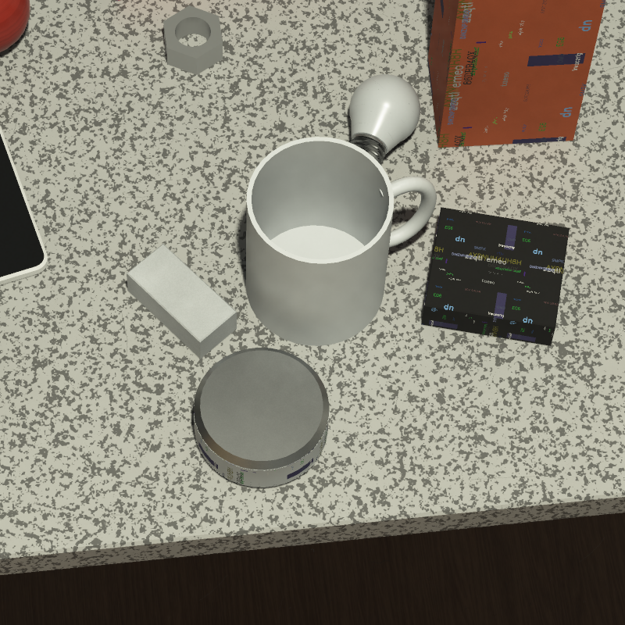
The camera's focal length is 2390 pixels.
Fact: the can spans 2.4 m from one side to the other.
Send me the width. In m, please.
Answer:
2.4 m can't be right. It looks like about 0.08 m.
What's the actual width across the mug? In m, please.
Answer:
about 0.1 m
